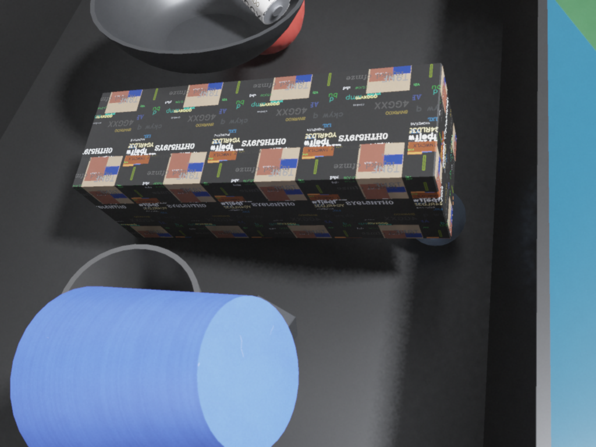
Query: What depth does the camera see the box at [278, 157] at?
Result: 35.8cm.
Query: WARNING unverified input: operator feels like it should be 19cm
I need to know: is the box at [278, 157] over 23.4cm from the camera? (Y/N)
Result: Y.
